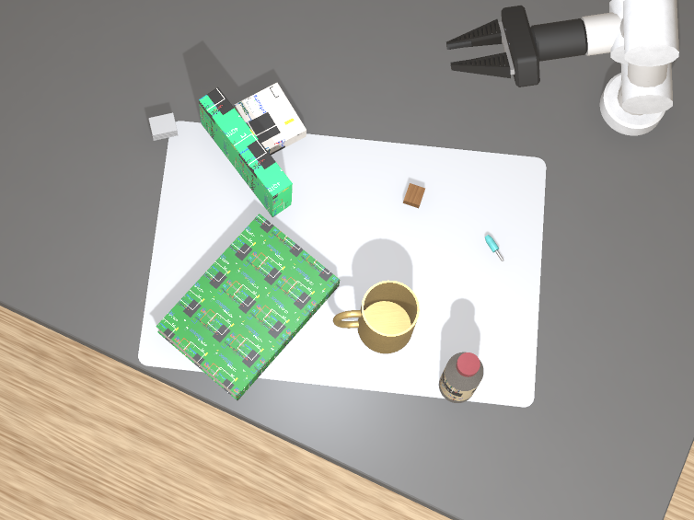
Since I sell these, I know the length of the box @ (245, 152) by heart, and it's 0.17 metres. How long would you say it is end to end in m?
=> 0.17 metres
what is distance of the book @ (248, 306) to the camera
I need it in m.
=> 1.87 metres
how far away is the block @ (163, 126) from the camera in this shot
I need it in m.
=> 1.96 metres
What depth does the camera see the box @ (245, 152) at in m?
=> 1.88 metres
